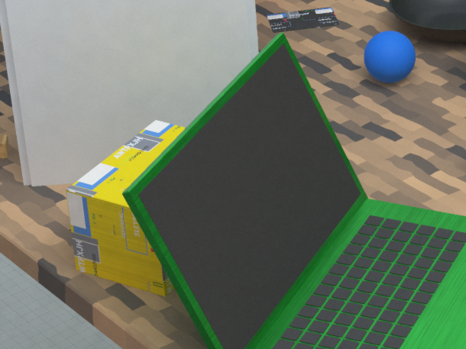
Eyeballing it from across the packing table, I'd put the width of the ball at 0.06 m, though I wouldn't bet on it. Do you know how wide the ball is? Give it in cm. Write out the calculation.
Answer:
Depth ≈ 210.6 cm
Edges: (371, 38), (407, 74)
Apparent span = √((407 − 371)² + (74 − 38)²) = 51 px
Focal length ≈ 1780 px
True span = depth × apparent span ÷ focal length = 210.6 × 51 ÷ 1780 = 6.0 cm
